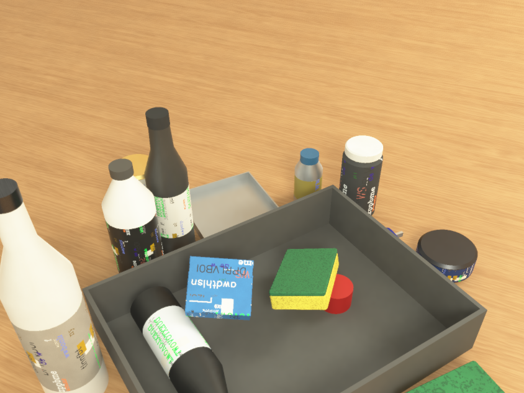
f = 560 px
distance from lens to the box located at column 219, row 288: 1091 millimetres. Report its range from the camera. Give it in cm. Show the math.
Depth = 109.1 cm (your figure)
No estimate is needed, so the answer is 109.1 cm.
